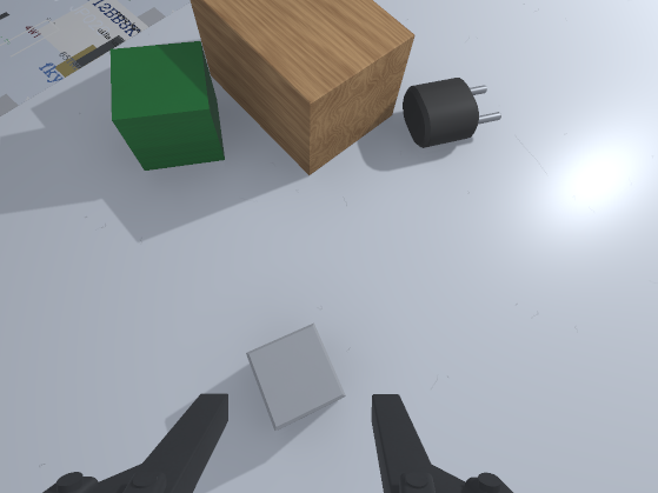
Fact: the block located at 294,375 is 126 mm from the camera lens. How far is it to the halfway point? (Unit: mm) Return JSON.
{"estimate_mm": 63}
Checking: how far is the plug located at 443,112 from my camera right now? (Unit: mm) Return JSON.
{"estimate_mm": 165}
